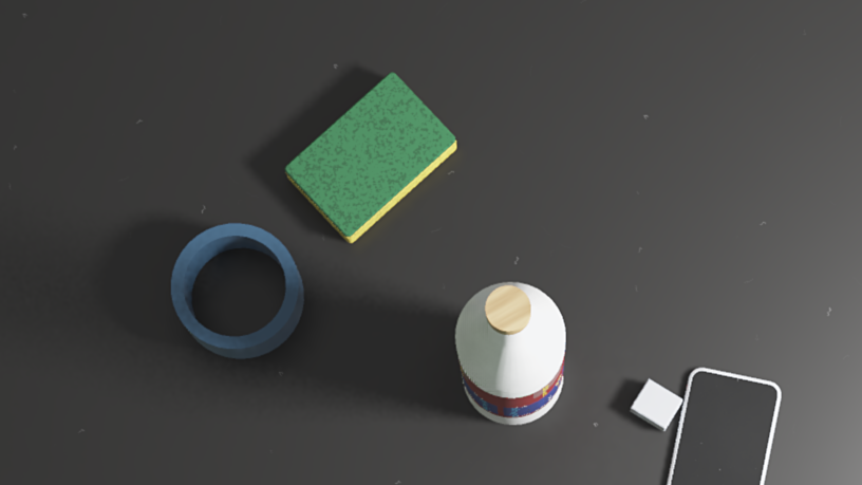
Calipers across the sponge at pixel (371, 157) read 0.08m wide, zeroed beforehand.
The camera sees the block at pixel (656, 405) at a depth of 2.17m.
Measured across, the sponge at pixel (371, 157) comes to 0.08m.
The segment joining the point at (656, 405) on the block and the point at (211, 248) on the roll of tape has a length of 0.37m.
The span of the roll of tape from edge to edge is 0.1m.
